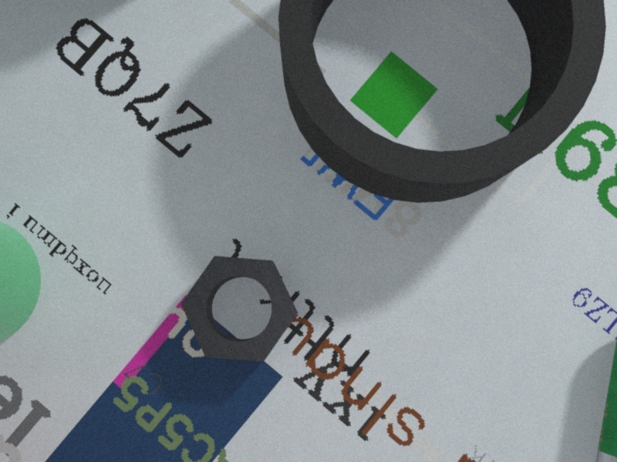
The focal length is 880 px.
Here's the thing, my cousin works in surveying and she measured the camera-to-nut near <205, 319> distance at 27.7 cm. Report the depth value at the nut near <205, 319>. 27.7 cm
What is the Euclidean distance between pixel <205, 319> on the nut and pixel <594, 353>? 13 cm
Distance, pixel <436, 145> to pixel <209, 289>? 9.2 cm
